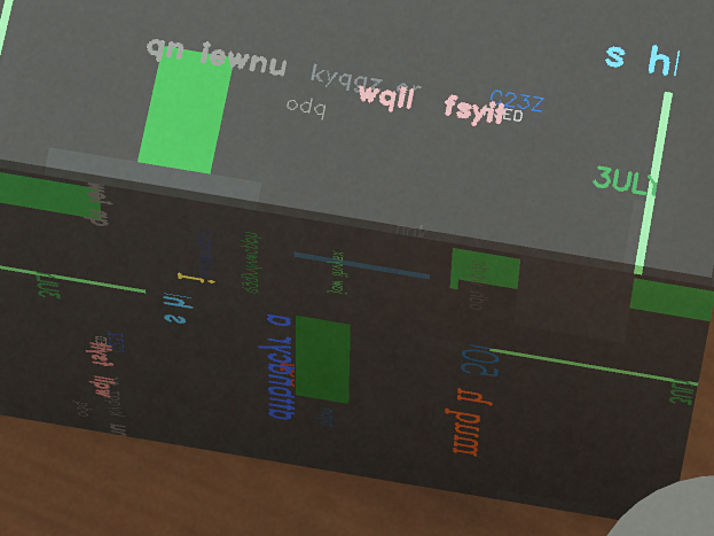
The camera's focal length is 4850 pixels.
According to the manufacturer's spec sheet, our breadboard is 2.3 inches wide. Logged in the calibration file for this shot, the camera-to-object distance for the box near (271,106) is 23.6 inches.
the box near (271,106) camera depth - 23.6 inches
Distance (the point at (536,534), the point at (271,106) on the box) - 3.7 inches
